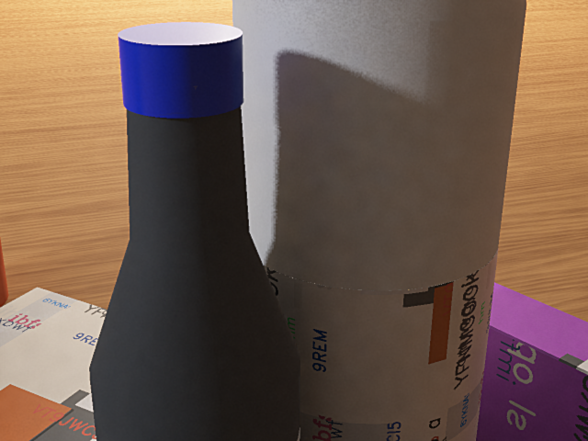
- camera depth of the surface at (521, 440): 13.6 inches
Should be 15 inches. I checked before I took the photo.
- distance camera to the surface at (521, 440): 15 inches
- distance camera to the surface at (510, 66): 10.1 inches
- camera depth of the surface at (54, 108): 42.7 inches
